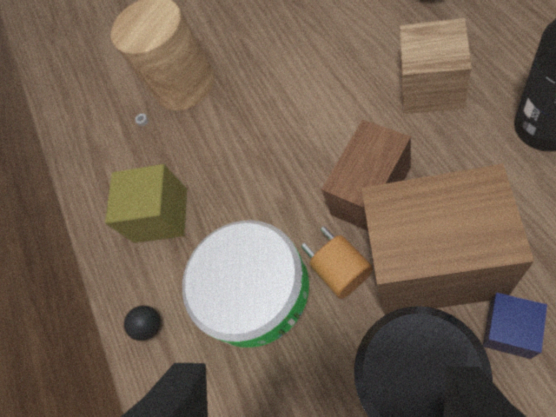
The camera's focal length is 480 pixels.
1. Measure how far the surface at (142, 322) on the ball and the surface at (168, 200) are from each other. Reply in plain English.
Roughly 9.2 cm in a straight line.
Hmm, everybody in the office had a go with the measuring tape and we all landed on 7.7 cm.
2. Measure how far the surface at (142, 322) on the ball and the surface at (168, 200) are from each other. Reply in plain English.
7.7 cm
